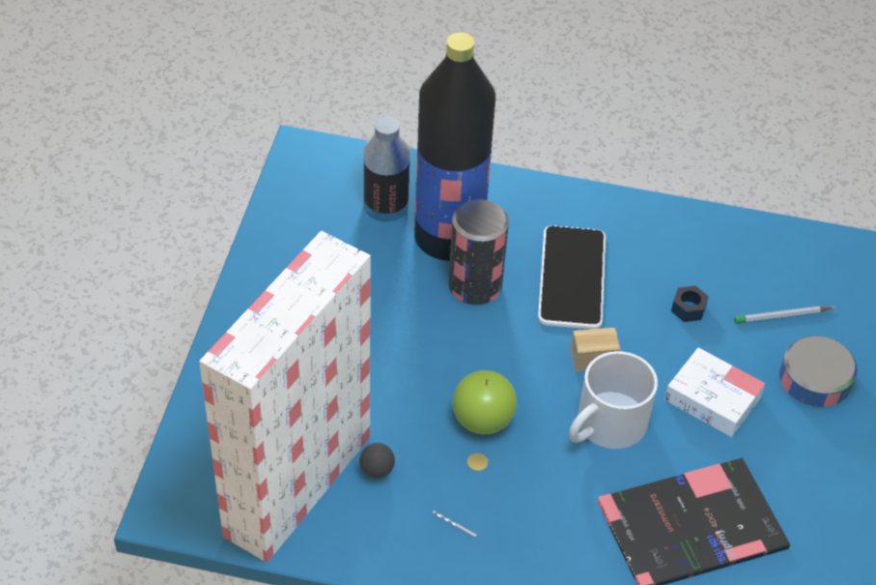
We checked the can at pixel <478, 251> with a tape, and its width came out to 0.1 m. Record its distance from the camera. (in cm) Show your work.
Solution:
Physical span = 10.0 cm (from the question)
Endpoints: (450, 250), (505, 254)
Apparent span = √((505 - 450)² + (254 - 250)²) = 55 px
Focal length ≈ 1610 px
Depth = focal length · physical span / apparent span = 1610 · 10.0 / 55 = 292.7 cm
